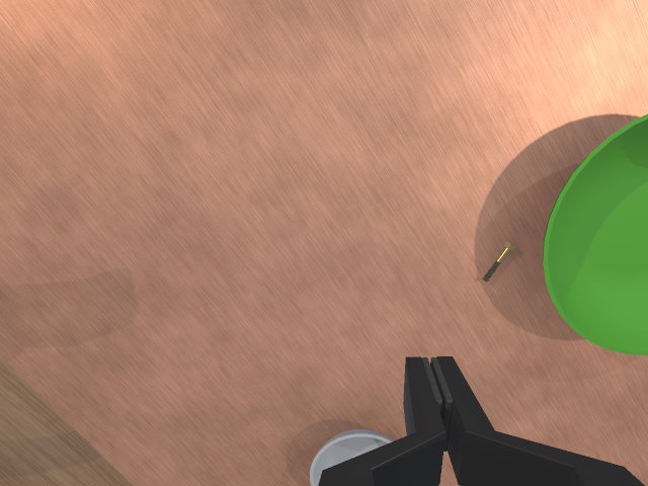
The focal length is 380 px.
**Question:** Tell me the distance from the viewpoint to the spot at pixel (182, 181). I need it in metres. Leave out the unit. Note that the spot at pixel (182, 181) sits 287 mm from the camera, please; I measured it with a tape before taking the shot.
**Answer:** 0.287

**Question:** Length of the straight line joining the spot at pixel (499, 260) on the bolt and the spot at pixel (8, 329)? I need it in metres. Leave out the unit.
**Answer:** 0.406

